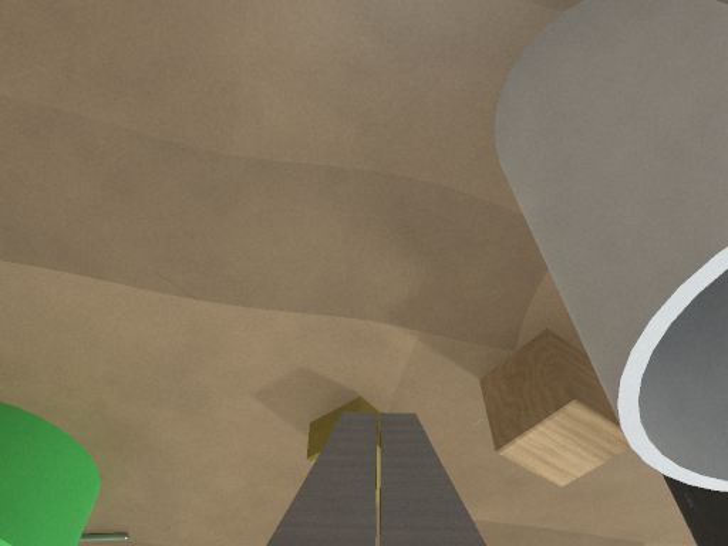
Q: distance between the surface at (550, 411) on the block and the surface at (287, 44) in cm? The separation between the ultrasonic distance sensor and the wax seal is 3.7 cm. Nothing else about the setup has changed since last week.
13.7 centimetres.
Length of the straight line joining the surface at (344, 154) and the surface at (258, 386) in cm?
10.6 centimetres.
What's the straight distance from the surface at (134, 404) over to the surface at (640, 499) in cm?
24 centimetres.
